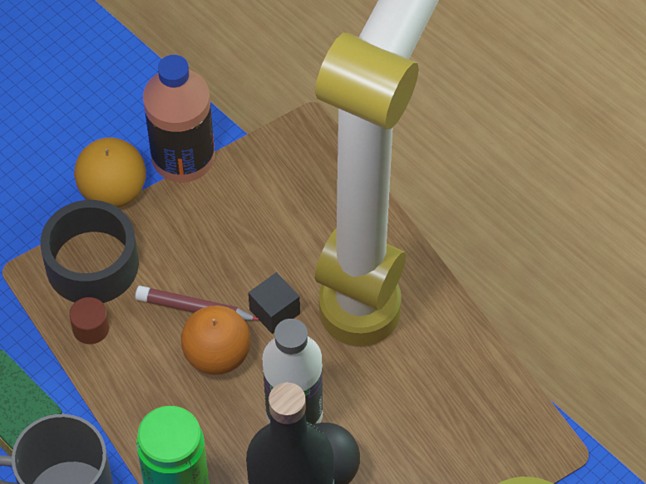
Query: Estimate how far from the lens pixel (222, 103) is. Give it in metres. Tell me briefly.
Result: It's about 3.49 metres away.
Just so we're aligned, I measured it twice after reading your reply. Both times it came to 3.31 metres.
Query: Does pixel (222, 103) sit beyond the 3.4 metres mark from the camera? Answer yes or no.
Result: no
